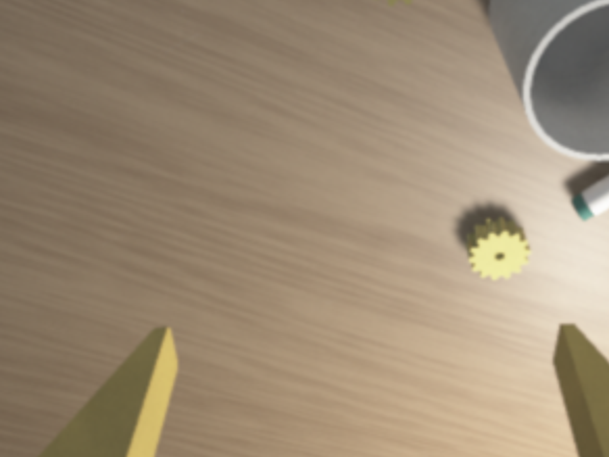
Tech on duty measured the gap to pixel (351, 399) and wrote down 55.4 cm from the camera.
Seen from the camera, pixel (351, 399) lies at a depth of 55.4 cm.
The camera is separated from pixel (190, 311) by 50.5 cm.
